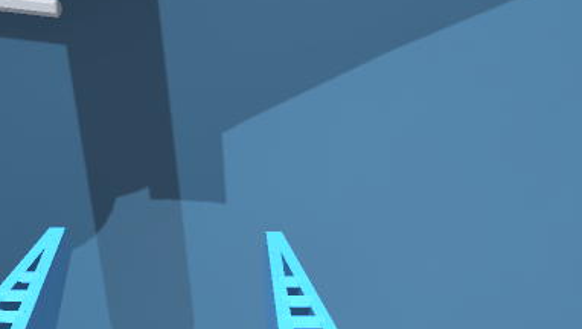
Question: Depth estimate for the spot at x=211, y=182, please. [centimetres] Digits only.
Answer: 16.2

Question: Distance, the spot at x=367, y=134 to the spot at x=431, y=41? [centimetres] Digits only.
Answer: 3.1

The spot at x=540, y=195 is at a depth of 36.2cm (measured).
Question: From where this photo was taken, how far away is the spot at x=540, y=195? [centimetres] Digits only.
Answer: 36.2

